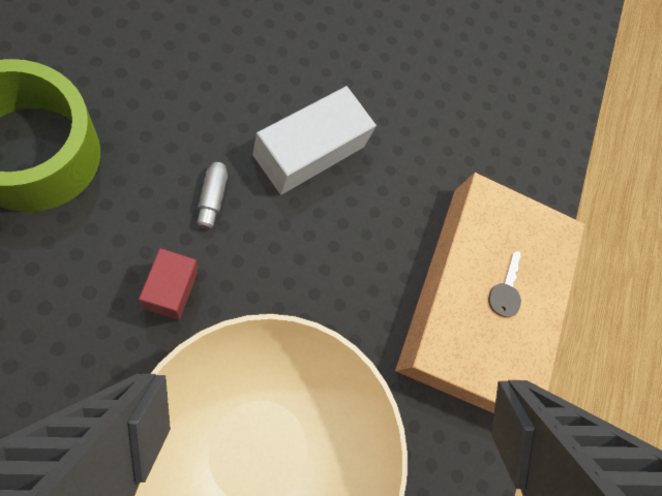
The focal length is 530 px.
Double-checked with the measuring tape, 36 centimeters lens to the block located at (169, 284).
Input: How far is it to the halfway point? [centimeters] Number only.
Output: 18
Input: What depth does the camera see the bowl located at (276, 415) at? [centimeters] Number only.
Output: 38.3
